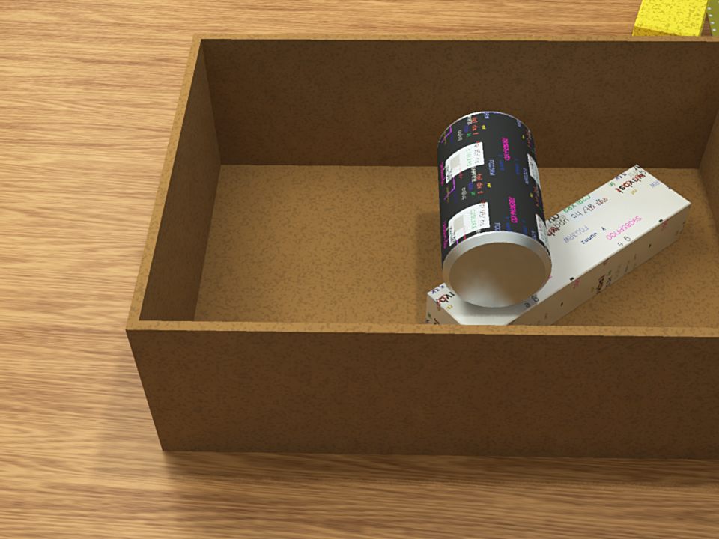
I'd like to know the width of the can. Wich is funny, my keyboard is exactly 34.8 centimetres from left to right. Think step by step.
Distance ≈ 61.5 cm
Opposite edges: (440, 211), (543, 207)
Size in the image = √((543 - 440)² + (211 - 207)²) = 103 px
Focal length ≈ 990 px
Physical size = distance · size in the image / focal length = 61.5 · 103 / 990 = 6.4 cm
